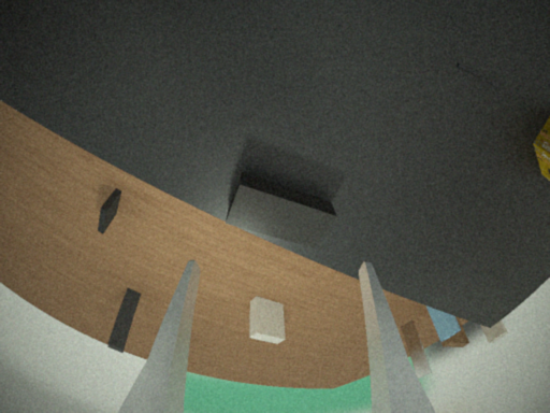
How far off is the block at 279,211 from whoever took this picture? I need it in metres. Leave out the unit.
0.224
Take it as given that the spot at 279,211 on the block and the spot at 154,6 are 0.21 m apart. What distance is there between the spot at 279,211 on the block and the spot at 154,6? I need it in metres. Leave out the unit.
0.21
